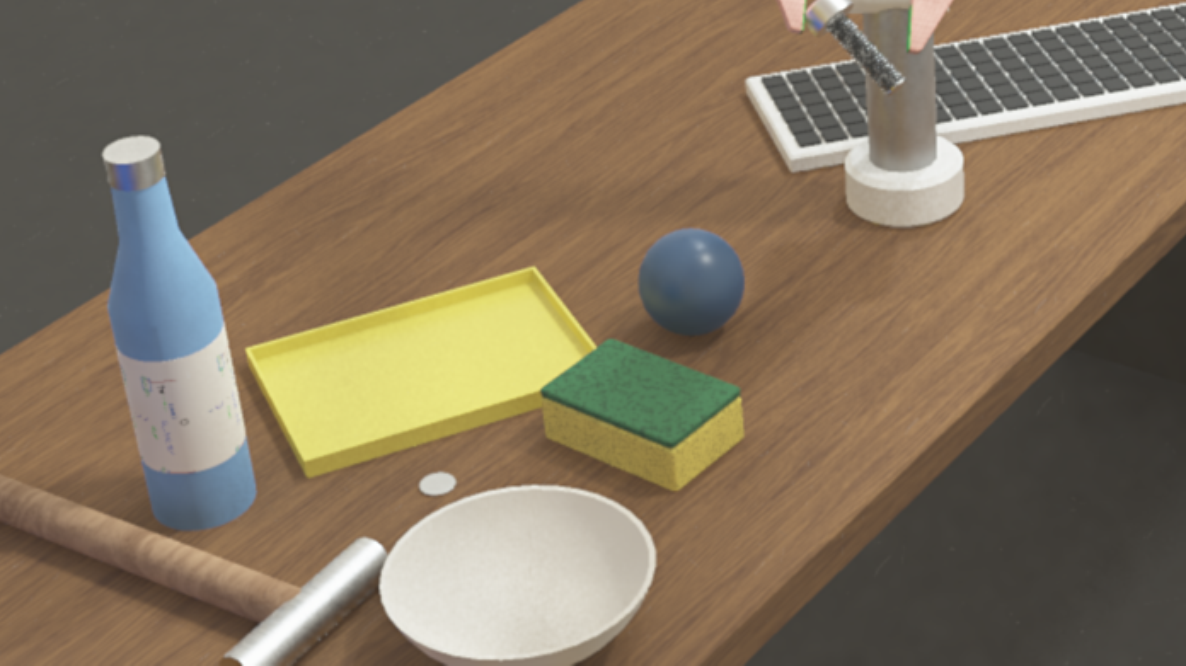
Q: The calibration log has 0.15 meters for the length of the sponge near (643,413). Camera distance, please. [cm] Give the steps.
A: Physical span ~ 15.0 cm (as stated)
Edge pixels: (554, 378), (728, 448)
Span in pixels = sqrt((728 - 554)**2 + (448 - 378)**2) = 188 px
Focal length ~ 2450 px
Depth = focal length * physical span / span in pixels = 2450 * 15.0 / 188 = 195.5 cm
